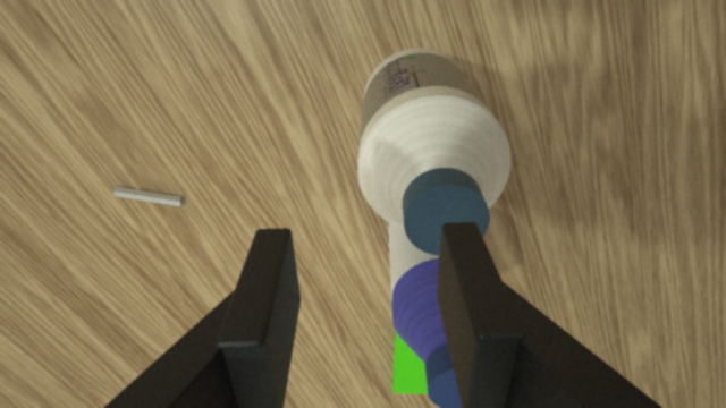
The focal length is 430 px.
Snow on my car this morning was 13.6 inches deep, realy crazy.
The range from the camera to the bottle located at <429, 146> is 6.3 inches.
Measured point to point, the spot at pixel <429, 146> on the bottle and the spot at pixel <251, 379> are 4.3 inches apart.
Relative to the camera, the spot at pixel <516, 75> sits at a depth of 10 inches.
